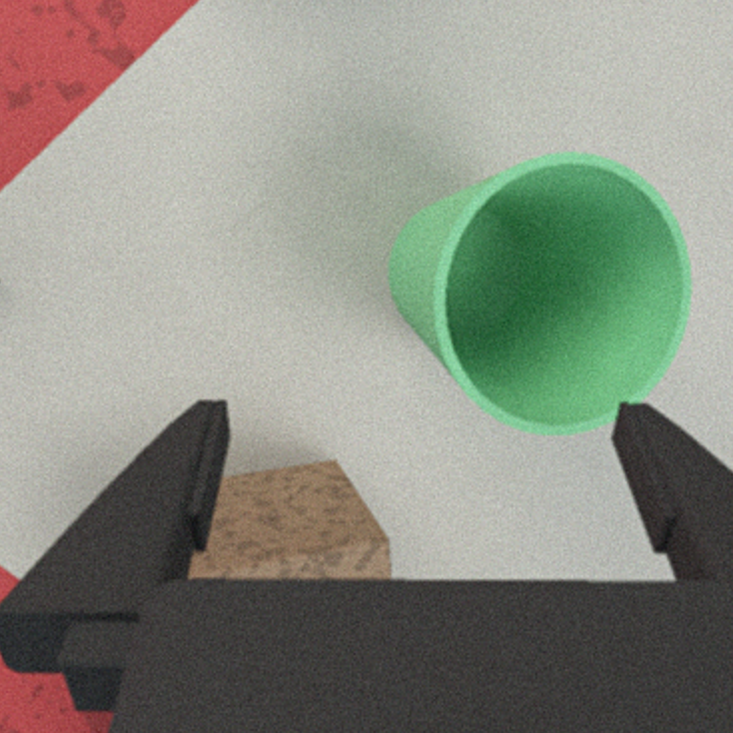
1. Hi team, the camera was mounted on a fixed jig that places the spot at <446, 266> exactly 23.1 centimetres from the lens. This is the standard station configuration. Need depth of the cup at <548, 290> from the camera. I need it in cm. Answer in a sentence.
The cup at <548, 290> sits 32 centimetres from the camera.
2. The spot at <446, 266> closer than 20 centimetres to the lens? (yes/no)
no
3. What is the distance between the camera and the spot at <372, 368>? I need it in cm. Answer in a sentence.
The spot at <372, 368> is at a depth of 33.5 centimetres.
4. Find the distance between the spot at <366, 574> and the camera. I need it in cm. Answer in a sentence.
Along the camera's viewing axis, the spot at <366, 574> is 25.9 centimetres out.
